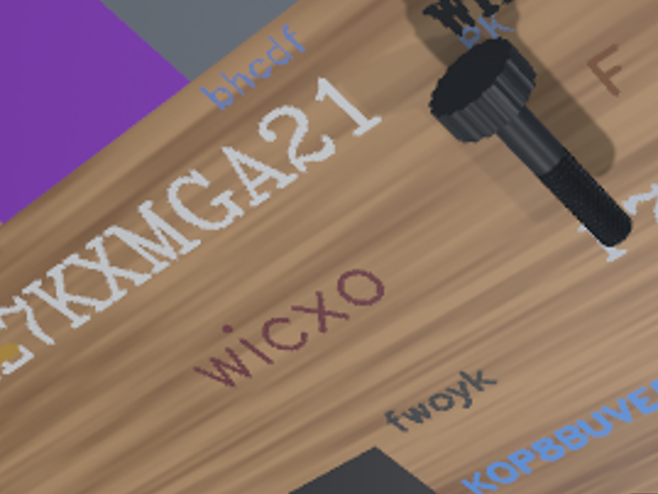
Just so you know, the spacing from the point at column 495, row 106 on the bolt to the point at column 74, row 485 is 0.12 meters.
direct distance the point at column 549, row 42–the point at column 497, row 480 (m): 0.093
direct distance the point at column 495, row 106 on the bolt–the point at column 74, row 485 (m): 0.12
